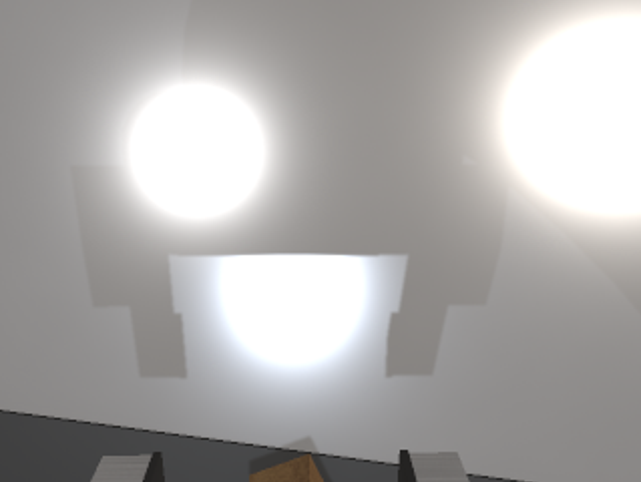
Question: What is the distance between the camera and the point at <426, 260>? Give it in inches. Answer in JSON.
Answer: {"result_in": 7.2}

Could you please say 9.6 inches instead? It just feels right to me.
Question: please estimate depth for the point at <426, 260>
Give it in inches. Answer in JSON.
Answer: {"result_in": 7.2}

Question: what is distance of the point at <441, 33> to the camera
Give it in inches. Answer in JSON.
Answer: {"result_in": 6.4}

